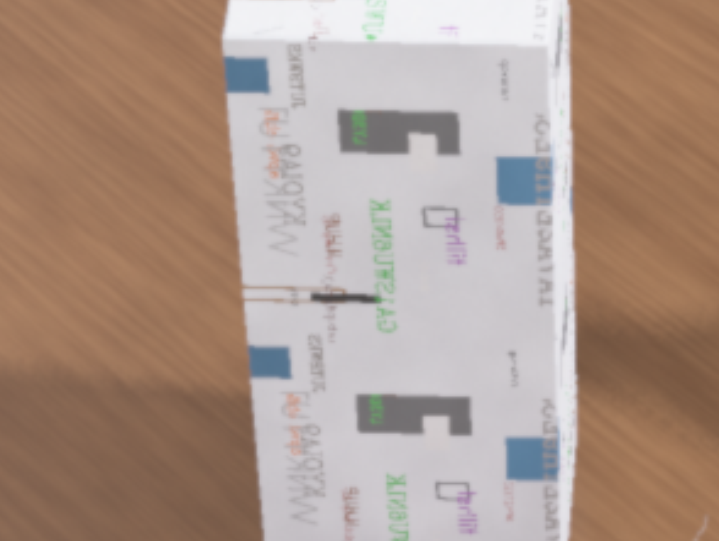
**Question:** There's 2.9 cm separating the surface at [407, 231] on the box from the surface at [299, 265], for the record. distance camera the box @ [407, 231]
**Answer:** 106.9 cm

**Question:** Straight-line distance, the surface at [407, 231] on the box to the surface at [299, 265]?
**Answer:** 2.9 cm

